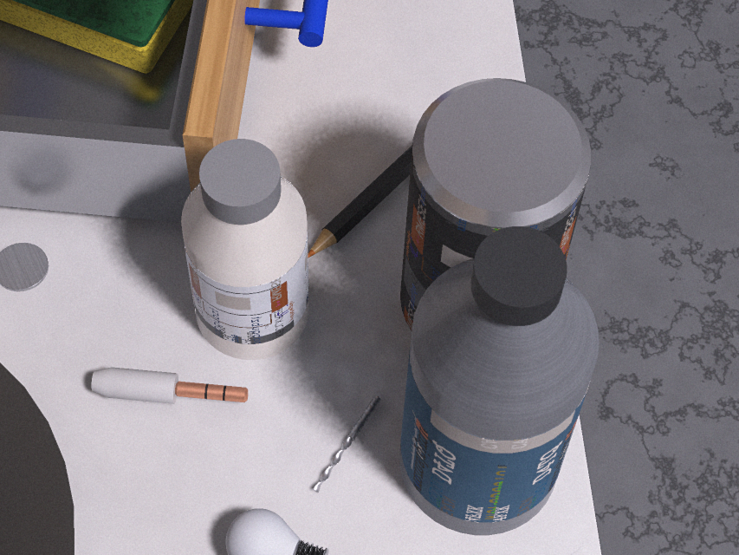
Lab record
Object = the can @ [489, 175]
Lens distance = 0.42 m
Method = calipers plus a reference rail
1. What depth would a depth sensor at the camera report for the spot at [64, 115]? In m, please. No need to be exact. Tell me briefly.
In camera coordinates, the spot at [64, 115] has a depth of 0.53 m.
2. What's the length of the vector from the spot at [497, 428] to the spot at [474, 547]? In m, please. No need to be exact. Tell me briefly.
As the crow flies, the spot at [497, 428] to the spot at [474, 547] is 0.08 m.
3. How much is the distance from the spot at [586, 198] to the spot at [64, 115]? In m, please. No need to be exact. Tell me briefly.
Measured point to point, the spot at [586, 198] and the spot at [64, 115] are 0.64 m apart.
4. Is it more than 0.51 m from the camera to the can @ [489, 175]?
no
